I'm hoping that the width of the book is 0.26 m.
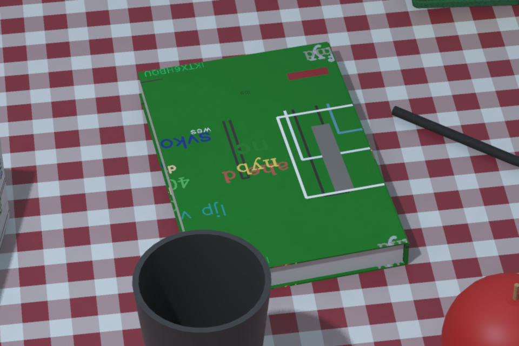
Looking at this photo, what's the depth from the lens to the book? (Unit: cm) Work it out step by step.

Physical size: about 11.8 cm
Edge pixels: (169, 199), (367, 140)
Apparent size = sqrt((367 - 169)^2 + (199 - 140)^2) = 207 px
Focal length: about 2130 px
Depth = focal length * physical size / apparent size = 2130 * 11.8 / 207 = 121.4 cm
